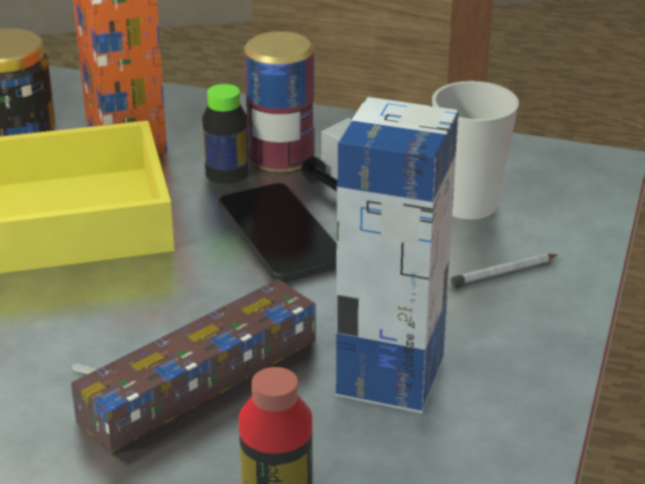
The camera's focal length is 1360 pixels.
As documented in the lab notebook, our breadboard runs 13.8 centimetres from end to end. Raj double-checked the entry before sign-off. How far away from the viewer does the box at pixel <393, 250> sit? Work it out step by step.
Actual size ~ 23.0 cm
Opposite edges: (381, 404), (399, 102)
Apparent size = sqrt((399 - 381)**2 + (404 - 102)**2) = 303 px
Depth = focal length * actual size / apparent size = 1360 * 23.0 / 303 = 103.2 cm
